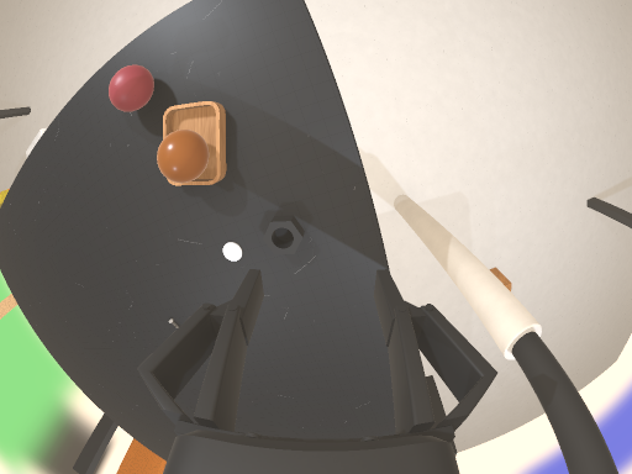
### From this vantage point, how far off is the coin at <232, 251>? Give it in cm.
around 30.7 centimeters

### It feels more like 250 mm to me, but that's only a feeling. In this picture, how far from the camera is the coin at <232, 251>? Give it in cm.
around 30.7 centimeters

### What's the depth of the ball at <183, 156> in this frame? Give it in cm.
around 21.2 centimeters

